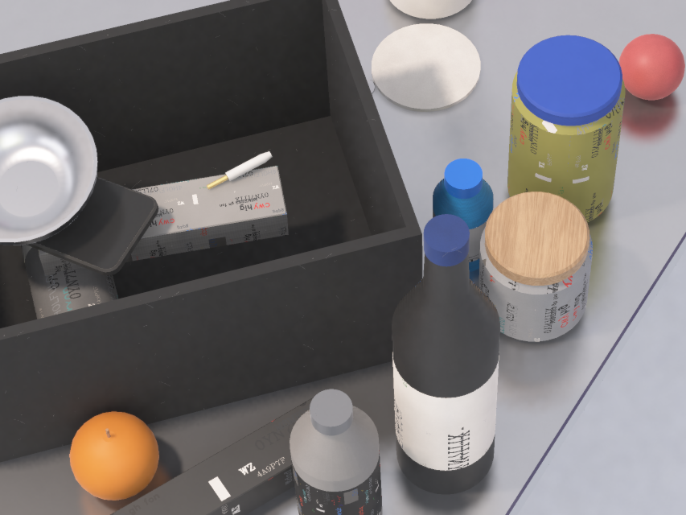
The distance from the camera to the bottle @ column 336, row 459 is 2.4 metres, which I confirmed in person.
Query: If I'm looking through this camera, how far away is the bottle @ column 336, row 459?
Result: That's 2.4 metres.
